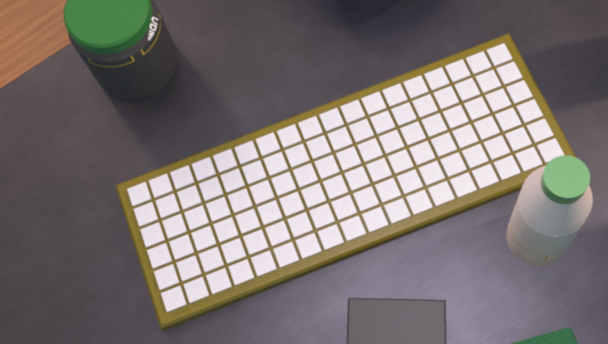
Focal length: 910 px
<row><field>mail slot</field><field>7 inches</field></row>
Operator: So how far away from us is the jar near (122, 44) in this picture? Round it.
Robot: approximately 28 inches
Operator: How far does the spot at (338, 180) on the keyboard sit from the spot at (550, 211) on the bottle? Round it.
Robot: approximately 7 inches
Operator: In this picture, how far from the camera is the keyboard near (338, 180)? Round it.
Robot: approximately 29 inches
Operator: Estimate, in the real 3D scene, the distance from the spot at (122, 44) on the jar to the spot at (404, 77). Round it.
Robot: approximately 9 inches
